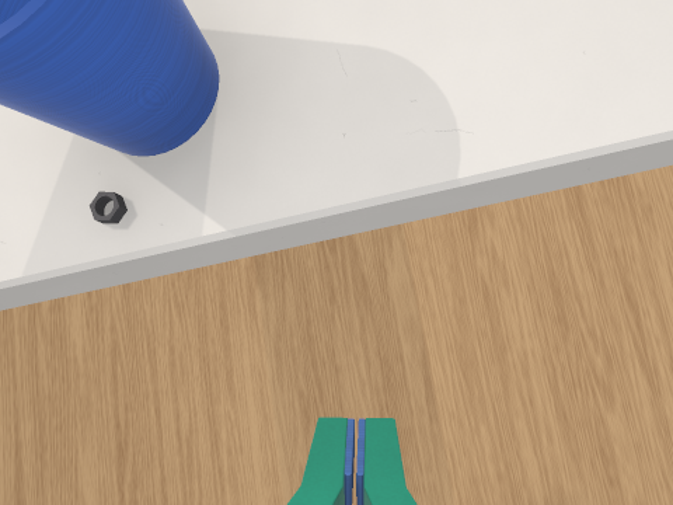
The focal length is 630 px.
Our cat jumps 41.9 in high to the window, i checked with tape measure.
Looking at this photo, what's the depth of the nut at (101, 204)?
approximately 8.5 in
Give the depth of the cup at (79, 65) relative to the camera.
approximately 6 in
